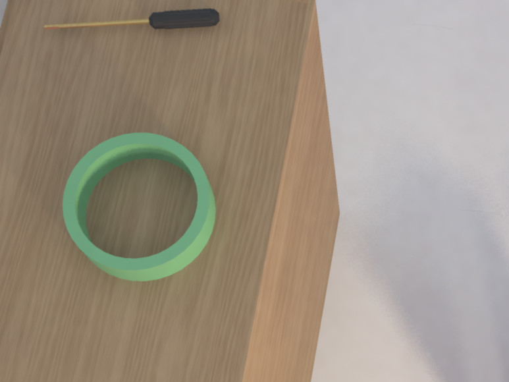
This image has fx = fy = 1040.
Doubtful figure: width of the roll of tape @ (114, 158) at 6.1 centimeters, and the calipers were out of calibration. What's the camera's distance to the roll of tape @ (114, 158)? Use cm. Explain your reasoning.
Actual size ~ 9.0 cm
Opposite edges: (73, 240), (204, 174)
Apparent size = sqrt((204 - 73)**2 + (240 - 174)**2) = 147 px
Depth = focal length * actual size / apparent size = 1040 * 9.0 / 147 = 63.7 cm
